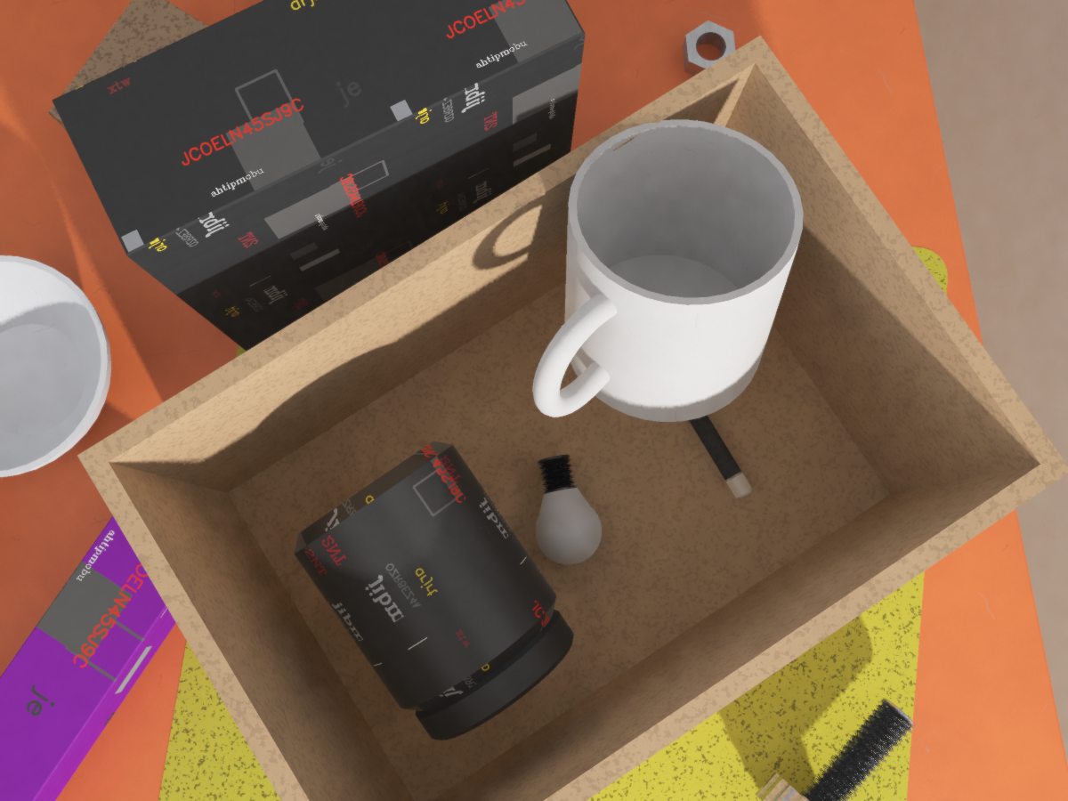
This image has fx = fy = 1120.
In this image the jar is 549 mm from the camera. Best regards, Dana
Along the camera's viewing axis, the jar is 549 mm out.
